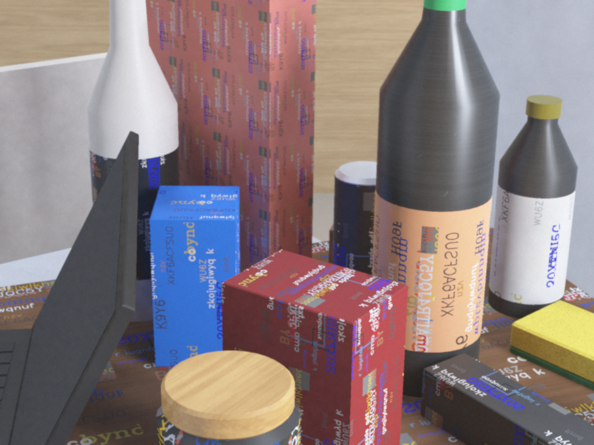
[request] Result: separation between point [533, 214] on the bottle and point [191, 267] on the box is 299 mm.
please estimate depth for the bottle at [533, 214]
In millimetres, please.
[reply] That's 961 mm.
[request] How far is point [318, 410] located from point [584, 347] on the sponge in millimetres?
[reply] It comes to 304 mm.
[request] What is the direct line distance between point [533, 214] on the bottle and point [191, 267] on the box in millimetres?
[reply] 299 mm
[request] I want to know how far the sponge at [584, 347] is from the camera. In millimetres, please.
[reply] The camera is 892 mm from the sponge at [584, 347].
